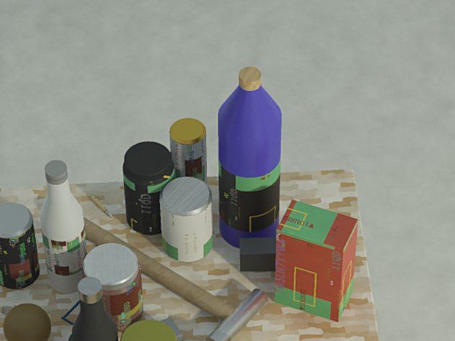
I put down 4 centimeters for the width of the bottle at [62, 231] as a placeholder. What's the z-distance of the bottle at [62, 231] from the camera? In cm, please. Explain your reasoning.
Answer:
Actual size ≈ 5.9 cm
Opposite edges: (41, 229), (83, 223)
Size in the image = √((83 - 41)² + (229 - 223)²) = 42 px
Focal length ≈ 1740 px
Depth = focal length × actual size / size in the image = 1740 × 5.9 / 42 = 244.4 cm
